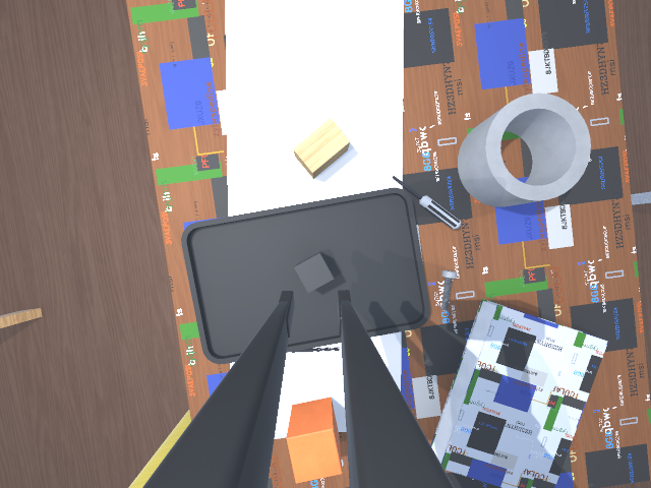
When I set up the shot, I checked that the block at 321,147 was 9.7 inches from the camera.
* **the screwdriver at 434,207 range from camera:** 10.4 inches
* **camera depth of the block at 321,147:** 9.7 inches
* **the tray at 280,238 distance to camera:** 10.7 inches
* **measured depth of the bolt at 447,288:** 10.7 inches
